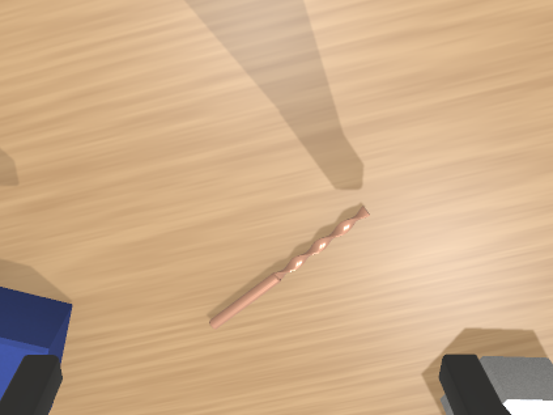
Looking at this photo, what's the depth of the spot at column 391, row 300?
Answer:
About 17.6 cm from the camera.
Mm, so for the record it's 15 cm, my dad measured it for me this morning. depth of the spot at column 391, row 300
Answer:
The depth is 15 cm.
